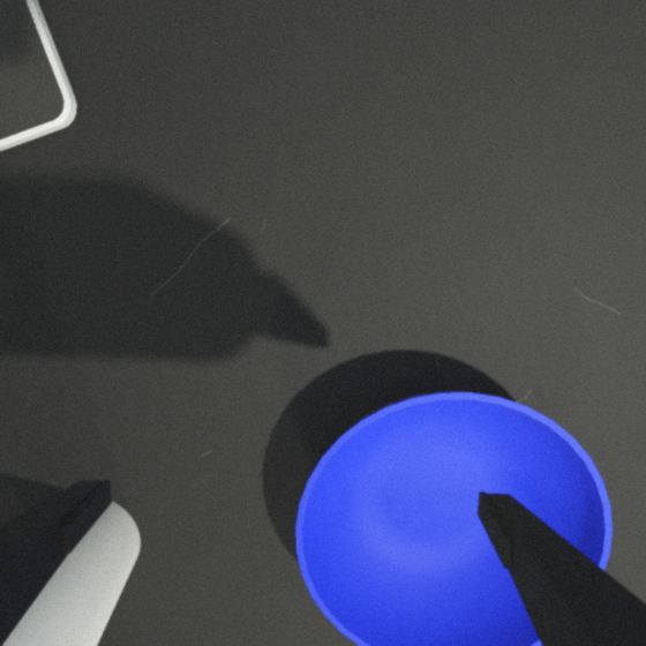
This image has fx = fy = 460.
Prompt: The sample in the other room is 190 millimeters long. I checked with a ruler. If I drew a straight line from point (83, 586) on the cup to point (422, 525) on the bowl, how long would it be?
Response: 169 millimeters

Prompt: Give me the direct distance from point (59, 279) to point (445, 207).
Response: 199 millimeters

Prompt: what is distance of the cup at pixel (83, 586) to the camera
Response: 206 millimeters

